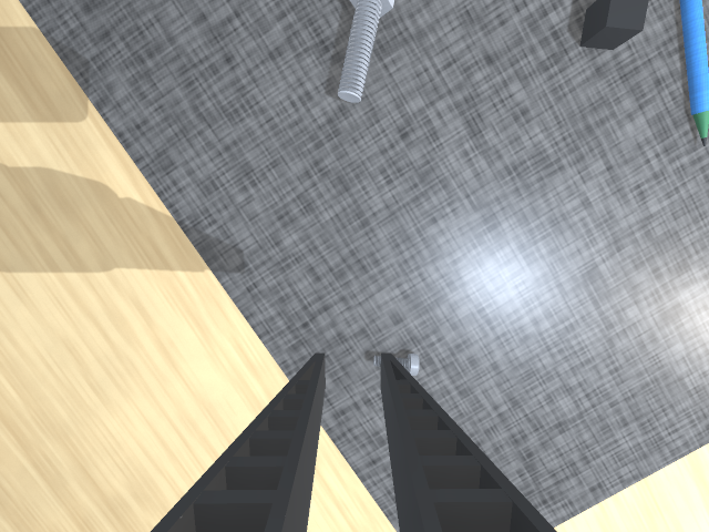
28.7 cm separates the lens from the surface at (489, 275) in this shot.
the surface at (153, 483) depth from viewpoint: 31.5 cm
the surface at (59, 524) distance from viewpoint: 32 cm
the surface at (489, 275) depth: 28.7 cm
